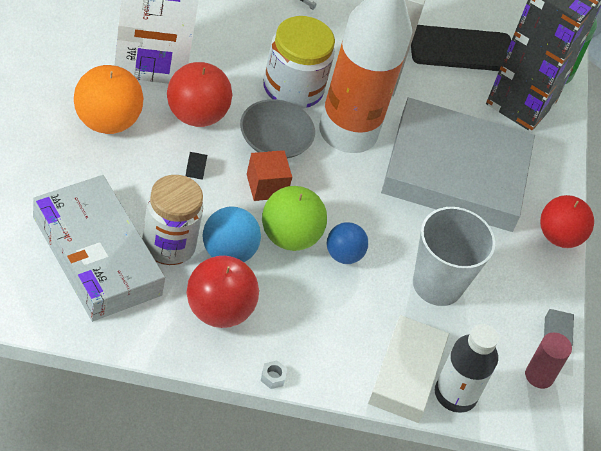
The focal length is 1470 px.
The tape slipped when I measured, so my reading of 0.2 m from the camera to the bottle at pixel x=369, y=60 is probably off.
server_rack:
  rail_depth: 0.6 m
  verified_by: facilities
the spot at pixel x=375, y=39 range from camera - 1.7 m
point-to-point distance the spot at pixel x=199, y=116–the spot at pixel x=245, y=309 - 0.3 m
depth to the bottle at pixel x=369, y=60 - 1.7 m
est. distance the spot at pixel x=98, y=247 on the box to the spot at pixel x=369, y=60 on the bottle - 0.4 m
